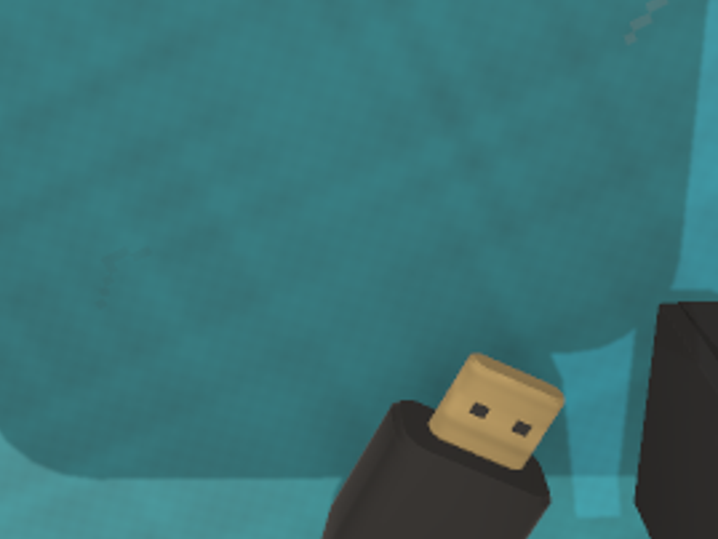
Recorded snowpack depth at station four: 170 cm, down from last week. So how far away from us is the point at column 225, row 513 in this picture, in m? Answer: Maybe 0.1 meters.
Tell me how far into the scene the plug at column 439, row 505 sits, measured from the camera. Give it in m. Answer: The camera is 0.092 meters from the plug at column 439, row 505.
